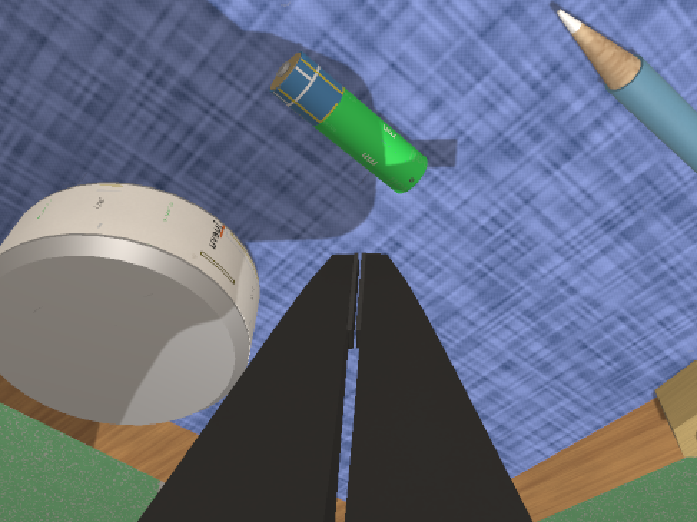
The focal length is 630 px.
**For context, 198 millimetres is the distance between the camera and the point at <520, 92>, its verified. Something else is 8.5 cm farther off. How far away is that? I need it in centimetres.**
28.3 cm.

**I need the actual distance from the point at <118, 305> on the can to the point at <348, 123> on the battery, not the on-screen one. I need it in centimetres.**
Approx. 9.4 cm.

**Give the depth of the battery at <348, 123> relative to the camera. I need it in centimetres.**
Approx. 19 cm.

